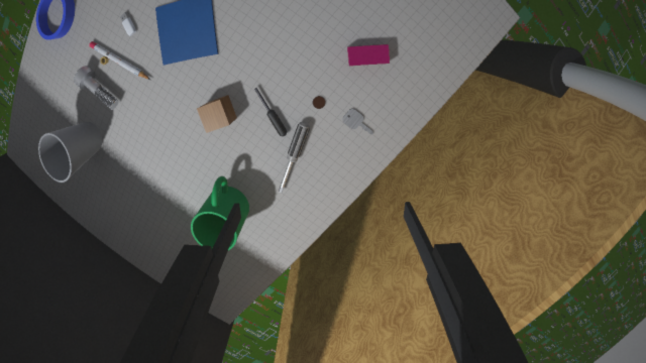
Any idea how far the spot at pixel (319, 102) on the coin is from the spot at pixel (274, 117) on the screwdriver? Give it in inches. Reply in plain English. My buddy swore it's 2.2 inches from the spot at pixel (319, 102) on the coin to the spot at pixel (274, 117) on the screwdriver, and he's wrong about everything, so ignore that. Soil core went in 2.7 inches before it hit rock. Roughly 2.7 inches.
